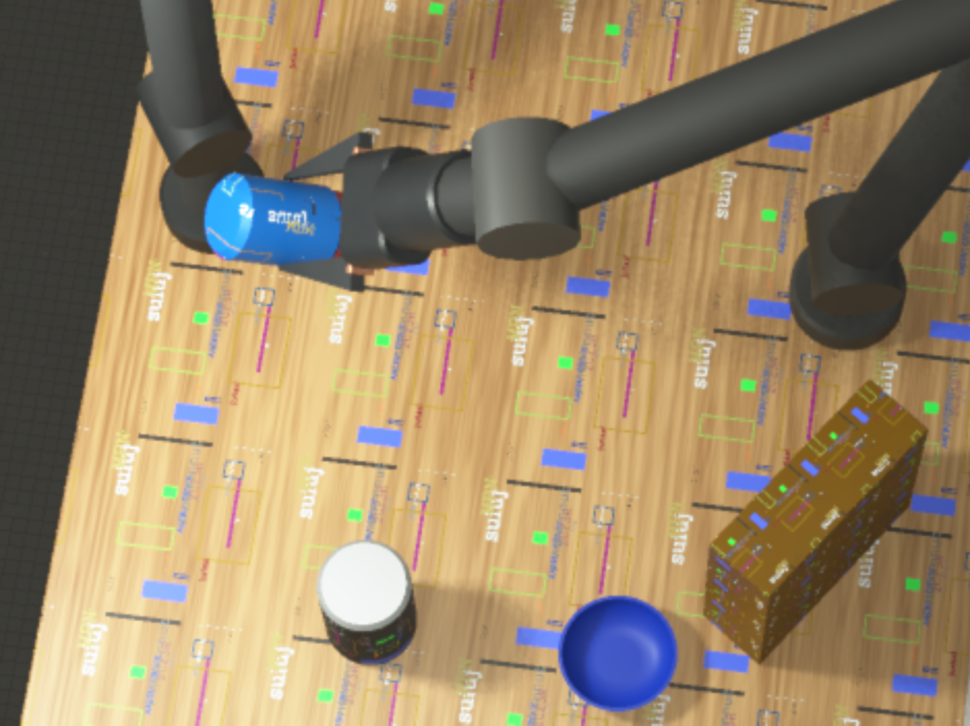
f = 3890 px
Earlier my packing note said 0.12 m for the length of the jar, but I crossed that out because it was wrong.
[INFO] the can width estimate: 0.07 m.
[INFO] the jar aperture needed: 0.06 m.
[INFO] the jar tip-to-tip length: 0.1 m.
